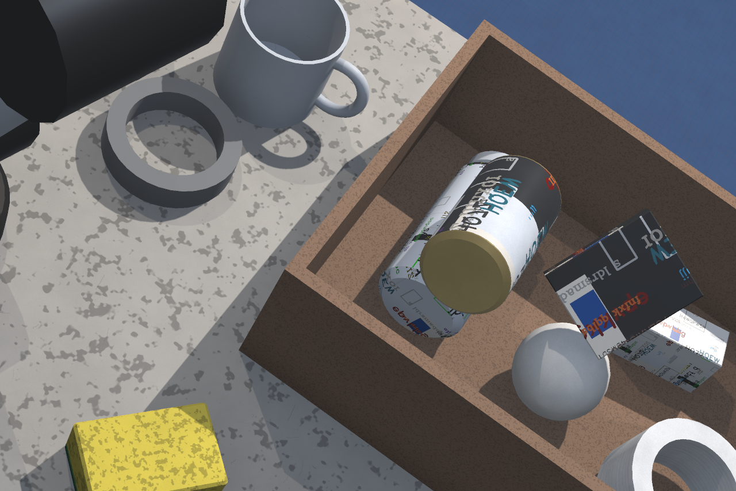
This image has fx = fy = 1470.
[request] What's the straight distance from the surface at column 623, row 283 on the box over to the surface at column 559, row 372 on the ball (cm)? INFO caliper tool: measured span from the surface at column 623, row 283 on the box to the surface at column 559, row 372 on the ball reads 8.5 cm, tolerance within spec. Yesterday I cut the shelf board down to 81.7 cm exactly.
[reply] 8.5
